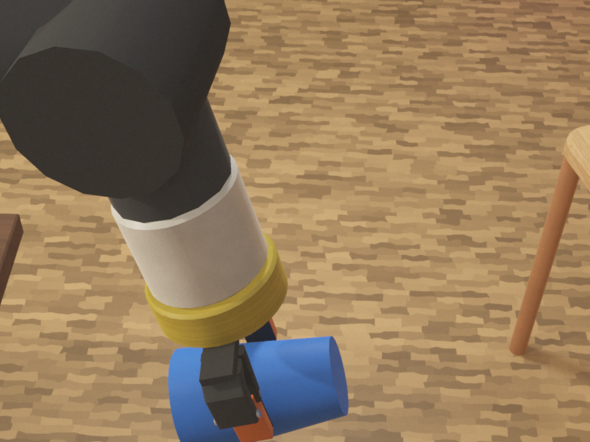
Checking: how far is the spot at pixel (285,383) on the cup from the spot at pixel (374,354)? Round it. 1.07 meters.
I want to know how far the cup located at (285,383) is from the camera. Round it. 0.57 meters.
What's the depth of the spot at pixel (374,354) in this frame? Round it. 1.63 meters.
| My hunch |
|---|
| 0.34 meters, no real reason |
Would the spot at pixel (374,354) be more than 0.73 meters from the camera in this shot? Yes.
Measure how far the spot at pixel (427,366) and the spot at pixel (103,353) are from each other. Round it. 0.54 meters.
